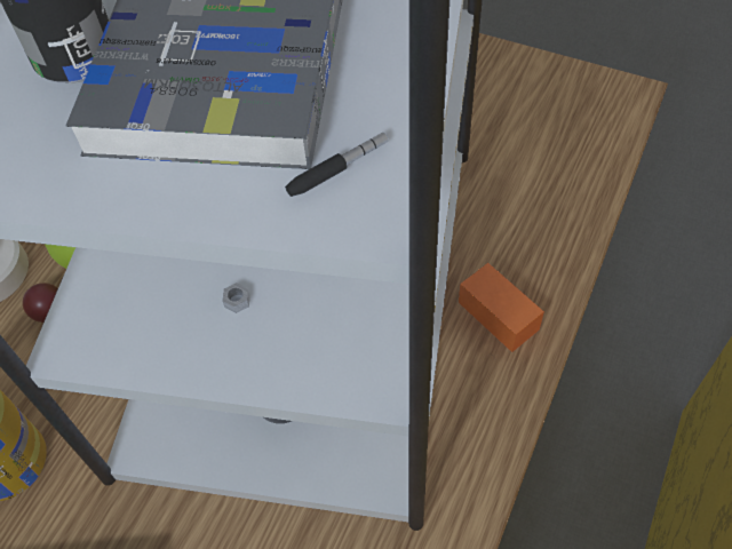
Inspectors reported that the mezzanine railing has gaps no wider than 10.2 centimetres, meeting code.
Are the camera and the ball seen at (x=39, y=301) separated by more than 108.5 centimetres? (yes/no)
No
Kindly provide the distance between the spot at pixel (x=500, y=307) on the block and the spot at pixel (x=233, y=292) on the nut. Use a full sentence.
The Euclidean distance from the spot at pixel (x=500, y=307) on the block to the spot at pixel (x=233, y=292) on the nut measures 31.6 centimetres.
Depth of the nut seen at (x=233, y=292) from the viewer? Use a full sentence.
The nut seen at (x=233, y=292) has a depth from the camera of 66.3 centimetres.
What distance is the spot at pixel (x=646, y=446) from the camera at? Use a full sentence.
The range from the camera to the spot at pixel (x=646, y=446) is 167.7 centimetres.
